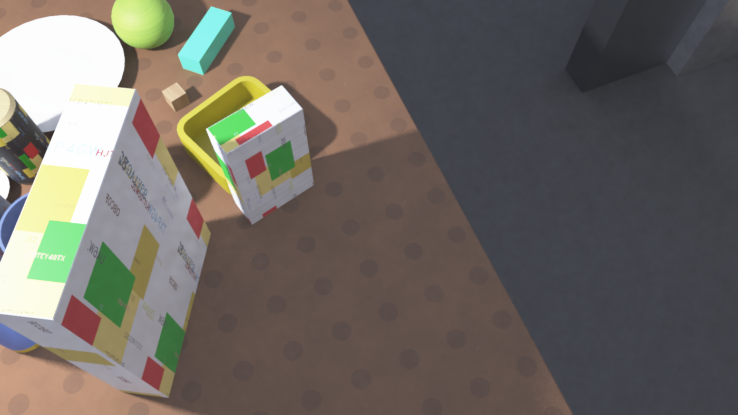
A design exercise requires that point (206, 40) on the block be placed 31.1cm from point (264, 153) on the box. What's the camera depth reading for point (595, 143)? 180.4cm
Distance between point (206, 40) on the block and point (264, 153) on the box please 29cm
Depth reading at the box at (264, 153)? 68cm
